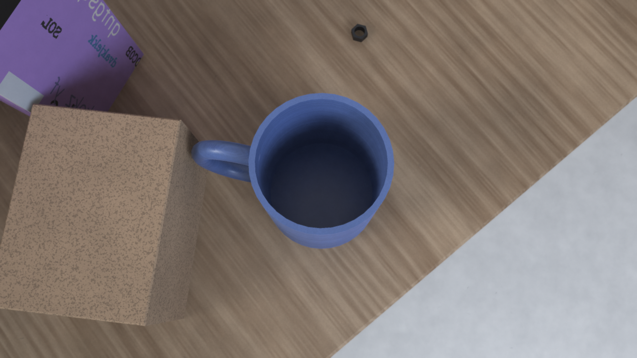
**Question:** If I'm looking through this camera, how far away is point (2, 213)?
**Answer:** Around 34.2 cm

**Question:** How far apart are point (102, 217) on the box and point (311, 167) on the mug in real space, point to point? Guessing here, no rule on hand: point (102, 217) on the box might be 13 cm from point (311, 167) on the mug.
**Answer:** Around 12.8 cm

